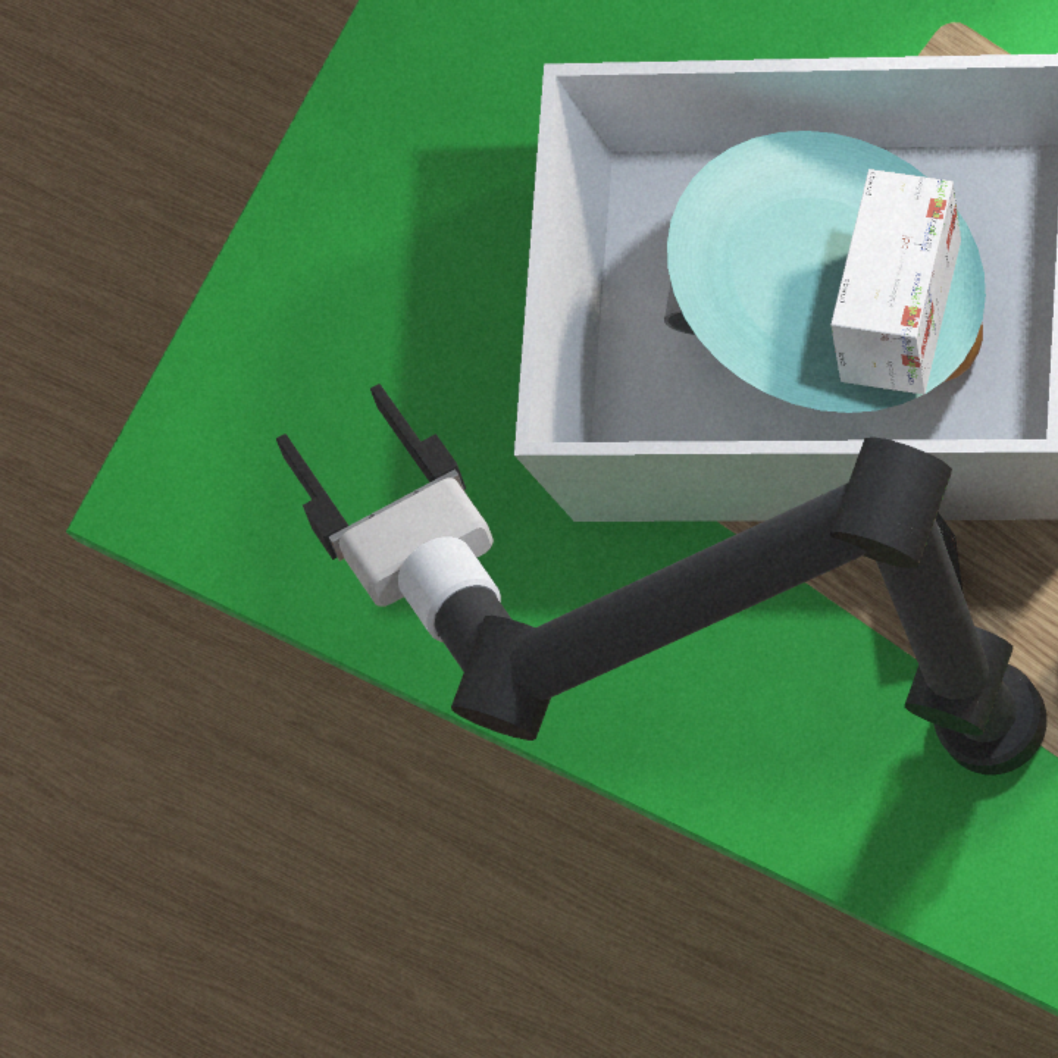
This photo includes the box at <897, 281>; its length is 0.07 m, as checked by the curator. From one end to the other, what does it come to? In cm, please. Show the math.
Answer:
Physical span ≈ 7.0 cm (your figure)
No estimate is needed, so the answer is 7.0 cm.
